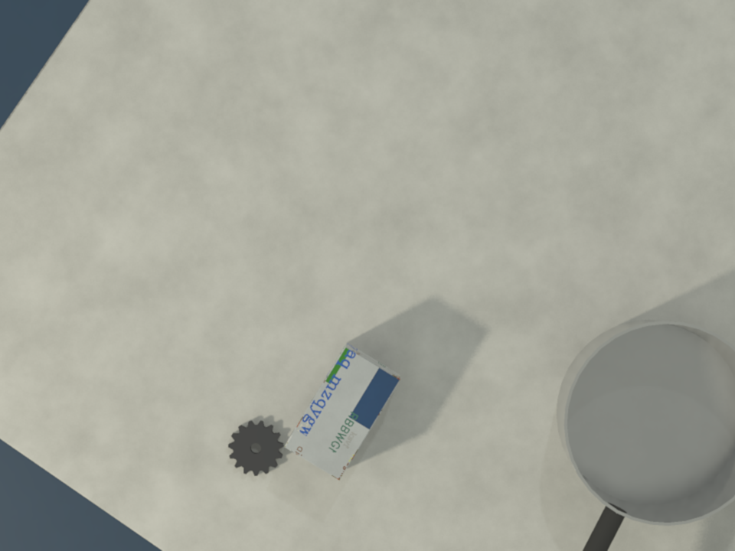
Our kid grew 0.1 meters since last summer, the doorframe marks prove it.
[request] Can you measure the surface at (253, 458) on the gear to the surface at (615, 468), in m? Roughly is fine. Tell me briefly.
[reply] ~0.4 meters
